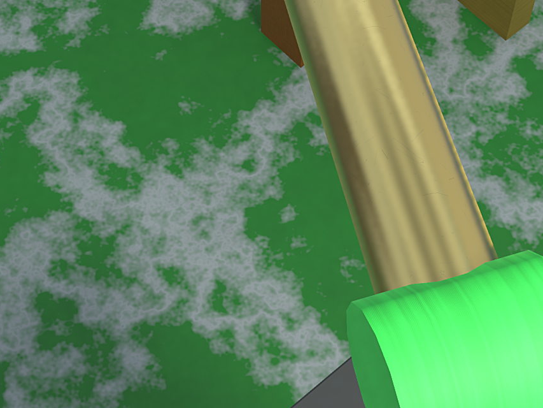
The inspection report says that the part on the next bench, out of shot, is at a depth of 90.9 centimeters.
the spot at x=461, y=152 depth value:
225.6 centimeters
